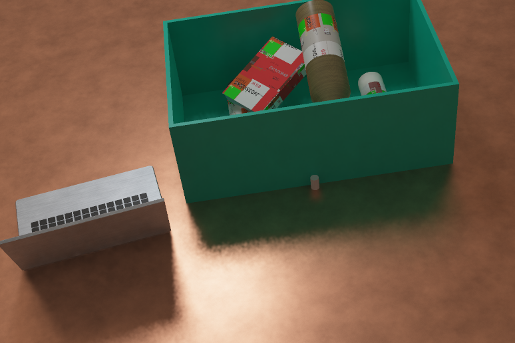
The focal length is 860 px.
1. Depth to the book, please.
About 2 meters
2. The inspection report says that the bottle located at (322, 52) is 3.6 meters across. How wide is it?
3.6 meters can't be right. It looks like about 0.08 meters.
